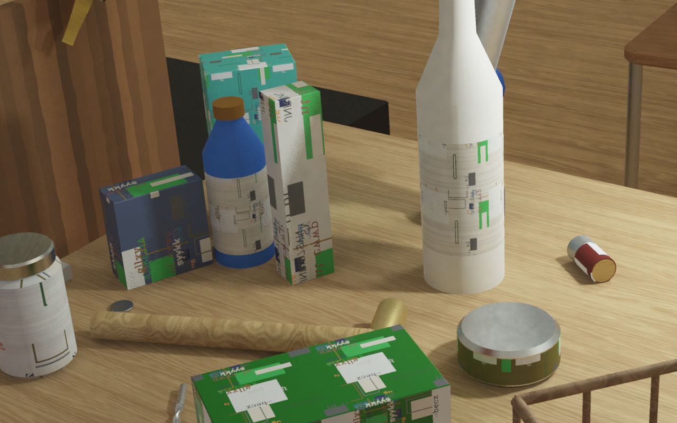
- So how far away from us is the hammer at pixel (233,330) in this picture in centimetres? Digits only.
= 106.8
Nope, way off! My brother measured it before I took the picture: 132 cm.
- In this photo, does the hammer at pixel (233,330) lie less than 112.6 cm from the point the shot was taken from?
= no
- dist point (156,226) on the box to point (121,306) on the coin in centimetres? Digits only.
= 10.2
